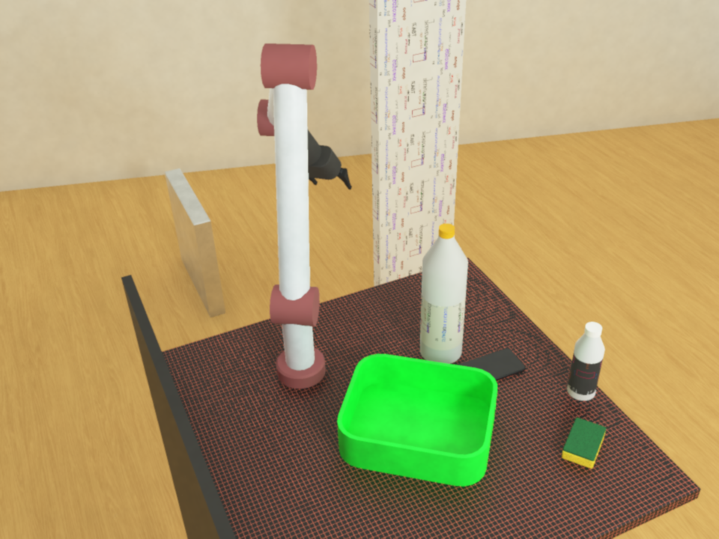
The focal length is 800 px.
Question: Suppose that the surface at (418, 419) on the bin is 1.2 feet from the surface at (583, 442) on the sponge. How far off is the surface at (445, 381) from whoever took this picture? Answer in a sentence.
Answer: That's 6.1 feet.

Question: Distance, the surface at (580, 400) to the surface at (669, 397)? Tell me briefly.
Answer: Straight line: 5.1 feet.

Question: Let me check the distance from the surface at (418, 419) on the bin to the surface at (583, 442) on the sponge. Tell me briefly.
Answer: Straight line: 1.2 feet.

